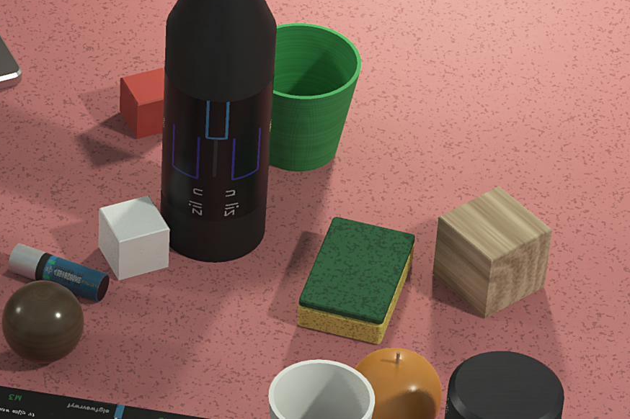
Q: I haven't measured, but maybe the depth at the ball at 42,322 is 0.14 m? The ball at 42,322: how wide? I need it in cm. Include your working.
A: Distance ≈ 223.6 cm
Edges: (1, 322), (83, 322)
Size in the image = 83 − 1 = 82 px
Focal length ≈ 3290 px
True size = distance × size in the image ÷ focal length = 223.6 × 82 ÷ 3290 = 5.6 cm
